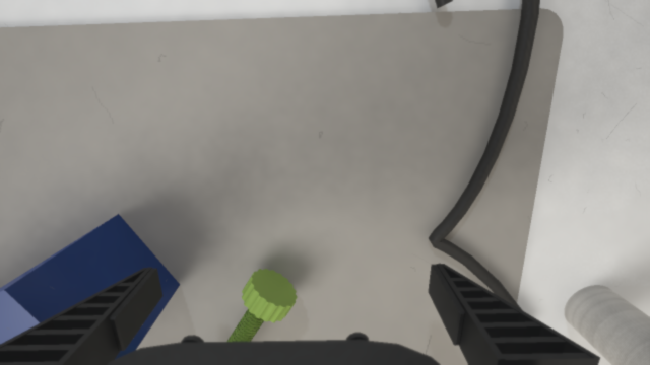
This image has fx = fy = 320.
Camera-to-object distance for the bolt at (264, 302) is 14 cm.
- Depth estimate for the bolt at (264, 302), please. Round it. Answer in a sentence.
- In camera coordinates, the bolt at (264, 302) has a depth of 14 cm.
